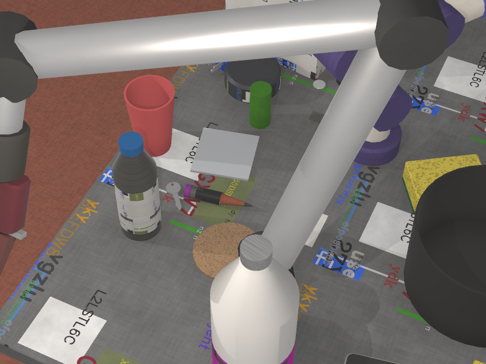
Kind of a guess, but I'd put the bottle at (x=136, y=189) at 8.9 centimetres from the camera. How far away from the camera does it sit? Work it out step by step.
True span ~ 5.5 cm
Edges: (114, 188), (158, 183)
Span in pixels = sqrt((158 - 114)**2 + (188 - 183)**2) = 44 px
Focal length ~ 940 px
Depth = focal length * true span / span in pixels = 940 * 5.5 / 44 = 117.5 cm
